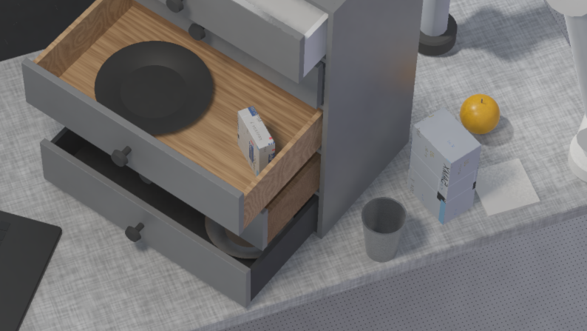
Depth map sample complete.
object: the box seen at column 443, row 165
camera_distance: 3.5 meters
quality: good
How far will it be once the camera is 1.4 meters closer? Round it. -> 2.1 meters
